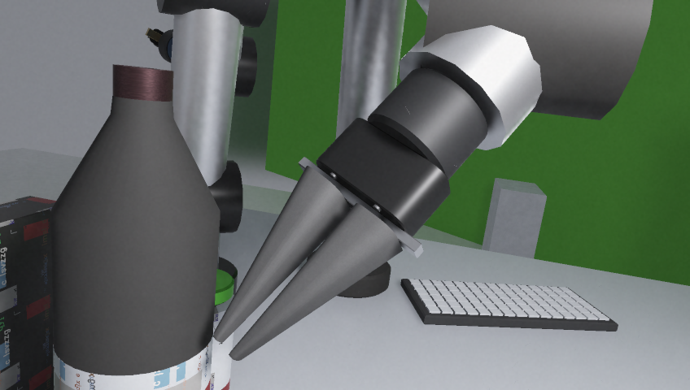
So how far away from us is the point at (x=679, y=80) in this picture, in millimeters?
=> 3034
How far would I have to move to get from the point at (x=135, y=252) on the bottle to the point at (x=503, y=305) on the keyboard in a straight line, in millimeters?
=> 616
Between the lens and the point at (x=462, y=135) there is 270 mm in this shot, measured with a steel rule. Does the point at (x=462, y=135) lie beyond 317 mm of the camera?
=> Nope.
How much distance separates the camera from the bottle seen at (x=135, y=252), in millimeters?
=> 240
